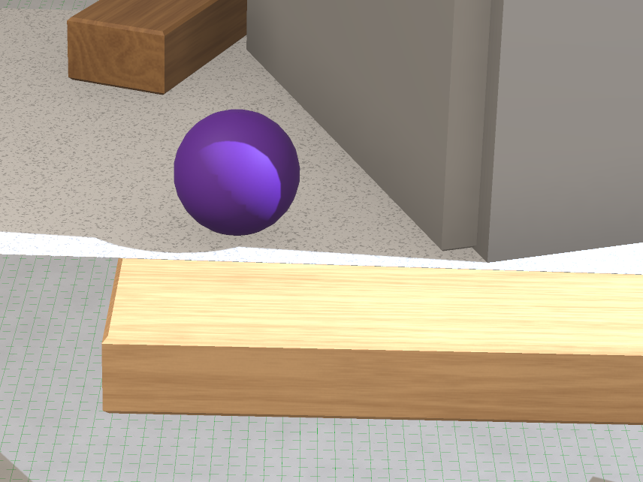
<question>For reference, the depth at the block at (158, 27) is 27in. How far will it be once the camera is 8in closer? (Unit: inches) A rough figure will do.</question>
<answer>That comes to 19in.</answer>
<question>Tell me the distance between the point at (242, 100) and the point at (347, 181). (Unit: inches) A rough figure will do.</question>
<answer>Going straight from the point at (242, 100) to the point at (347, 181) covers 3in.</answer>
